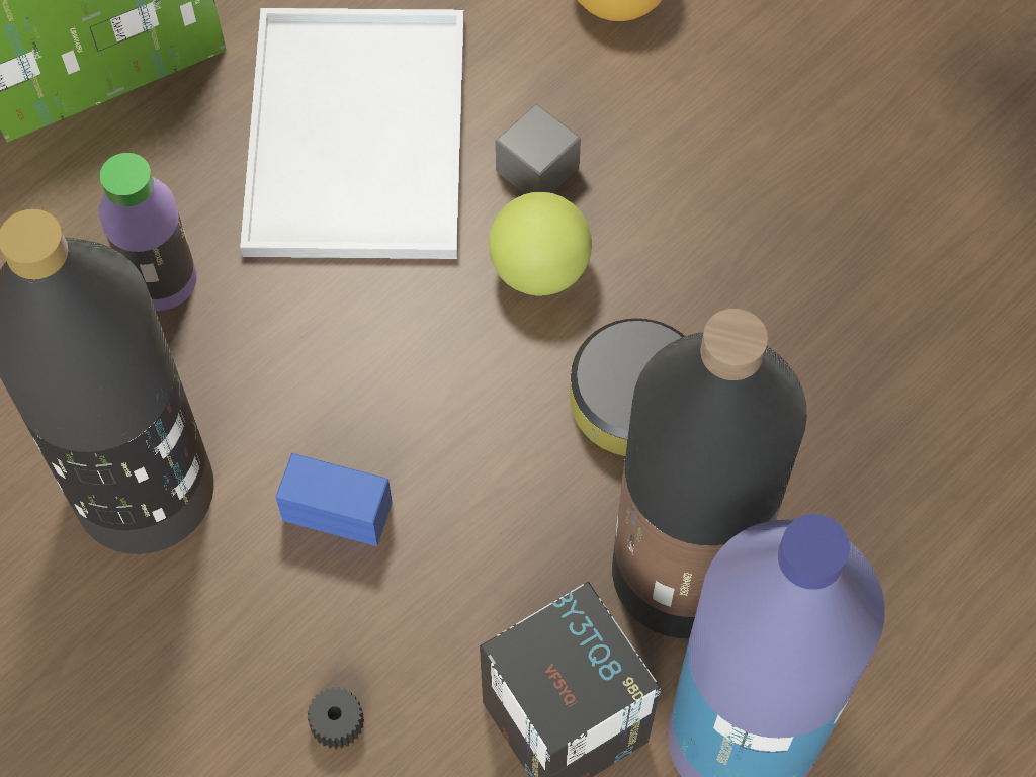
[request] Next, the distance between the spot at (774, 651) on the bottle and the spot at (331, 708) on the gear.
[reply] About 33.2 cm apart.
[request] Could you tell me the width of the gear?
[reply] That'd be about 3.2 cm.
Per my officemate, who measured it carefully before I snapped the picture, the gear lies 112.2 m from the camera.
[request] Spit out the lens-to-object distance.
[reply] That 112.2 m doesn't fit this picture. I'd estimate 112.2 cm.
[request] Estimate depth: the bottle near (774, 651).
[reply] Estimated at 89 cm.
